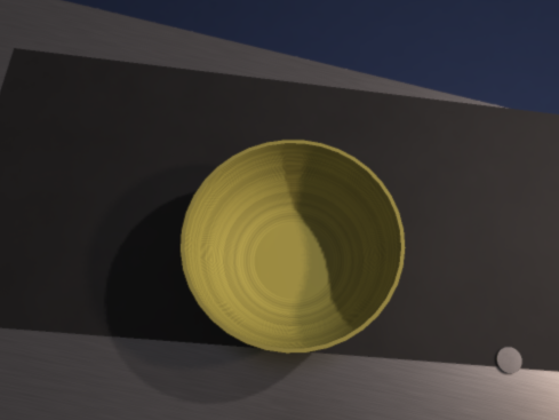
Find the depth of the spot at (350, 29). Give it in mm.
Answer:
1415 mm.
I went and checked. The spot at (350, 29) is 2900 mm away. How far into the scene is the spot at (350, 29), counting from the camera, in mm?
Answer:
2900 mm.
